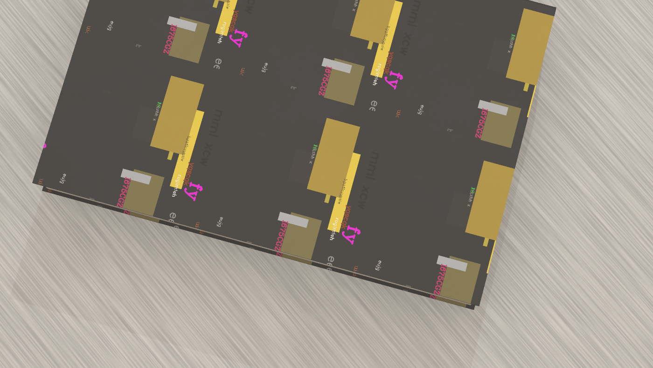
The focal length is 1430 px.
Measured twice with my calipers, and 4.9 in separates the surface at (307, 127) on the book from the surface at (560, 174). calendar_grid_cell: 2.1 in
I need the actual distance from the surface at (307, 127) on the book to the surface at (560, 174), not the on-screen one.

4.9 in

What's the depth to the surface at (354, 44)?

about 26.3 in

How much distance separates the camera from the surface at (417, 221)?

about 25.8 in

